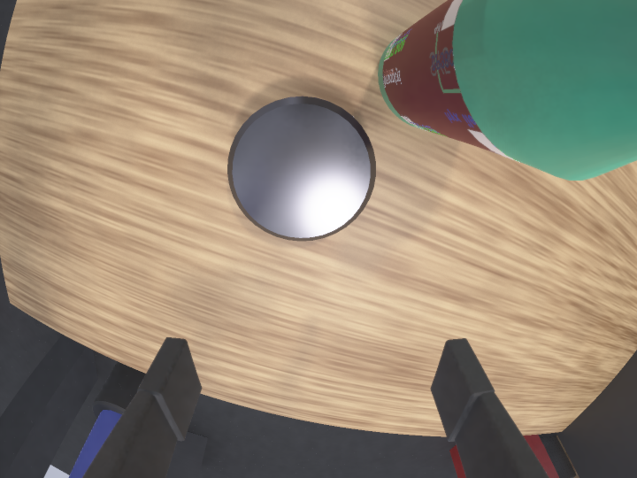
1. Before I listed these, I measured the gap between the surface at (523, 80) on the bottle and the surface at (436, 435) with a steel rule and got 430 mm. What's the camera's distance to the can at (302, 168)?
~170 mm.
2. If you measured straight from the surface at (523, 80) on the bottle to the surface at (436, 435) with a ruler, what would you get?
430 mm.
